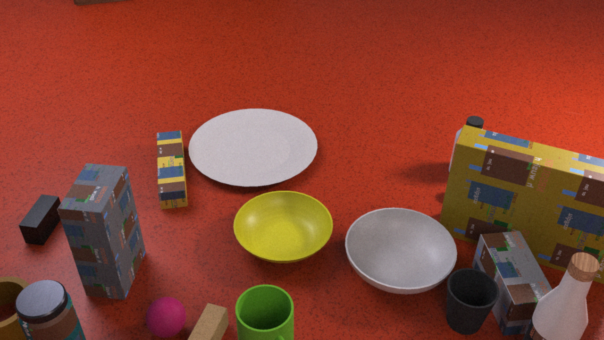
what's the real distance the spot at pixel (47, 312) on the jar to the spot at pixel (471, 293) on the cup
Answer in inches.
23 in.
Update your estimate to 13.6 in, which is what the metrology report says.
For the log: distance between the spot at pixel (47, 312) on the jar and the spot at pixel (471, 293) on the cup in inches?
13.6 in.
